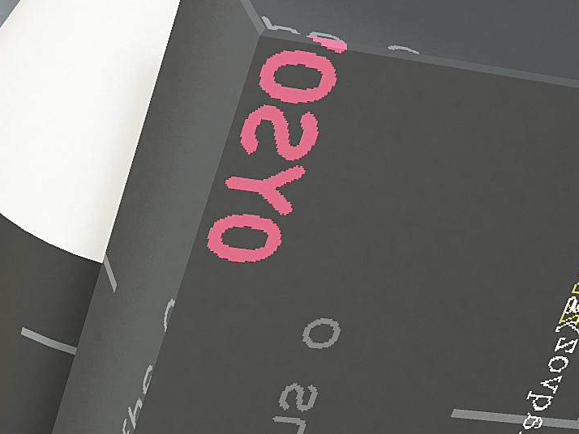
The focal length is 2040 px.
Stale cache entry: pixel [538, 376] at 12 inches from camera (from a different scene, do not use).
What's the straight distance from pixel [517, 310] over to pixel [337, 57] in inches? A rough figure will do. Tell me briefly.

roughly 2 inches

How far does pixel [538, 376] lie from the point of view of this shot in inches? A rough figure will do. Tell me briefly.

It's roughly 13 inches from the lens.

